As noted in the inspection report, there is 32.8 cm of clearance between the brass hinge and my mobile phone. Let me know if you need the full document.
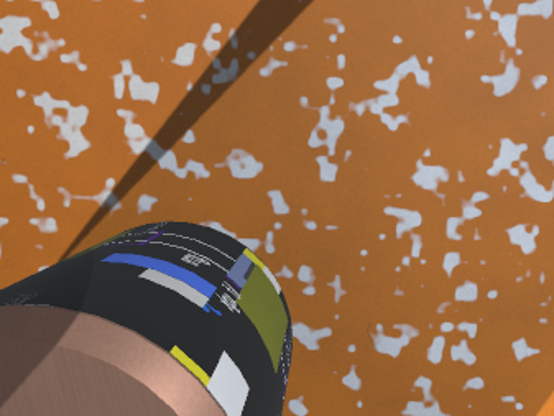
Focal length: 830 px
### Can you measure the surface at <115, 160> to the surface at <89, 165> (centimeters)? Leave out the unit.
0.7

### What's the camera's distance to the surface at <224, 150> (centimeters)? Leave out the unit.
23.4

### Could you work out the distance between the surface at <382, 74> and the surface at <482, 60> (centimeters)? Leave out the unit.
2.8

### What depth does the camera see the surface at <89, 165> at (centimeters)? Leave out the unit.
23.7

